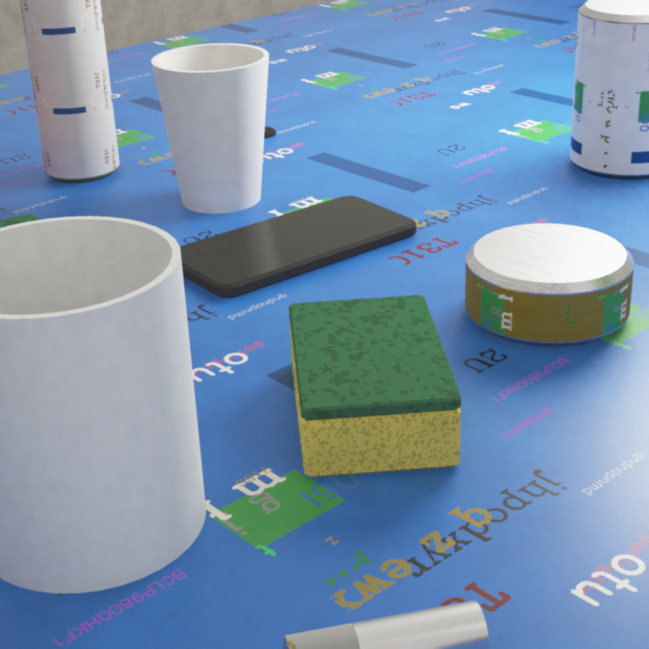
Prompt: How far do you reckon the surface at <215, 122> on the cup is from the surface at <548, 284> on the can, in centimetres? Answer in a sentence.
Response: The vector from the surface at <215, 122> on the cup to the surface at <548, 284> on the can has a length of 26.2 centimeters.

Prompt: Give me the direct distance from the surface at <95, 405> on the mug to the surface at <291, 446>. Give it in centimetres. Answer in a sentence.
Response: The direct distance between the surface at <95, 405> on the mug and the surface at <291, 446> works out to 13.3 centimeters.

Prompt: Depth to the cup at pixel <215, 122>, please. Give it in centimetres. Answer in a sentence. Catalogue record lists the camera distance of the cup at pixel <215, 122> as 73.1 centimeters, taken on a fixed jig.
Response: Seen from the camera, the cup at pixel <215, 122> lies at a depth of 73.1 centimeters.

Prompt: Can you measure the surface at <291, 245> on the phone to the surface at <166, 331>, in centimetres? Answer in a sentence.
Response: A string stretched from the surface at <291, 245> on the phone to the surface at <166, 331> would measure 28.9 centimeters.

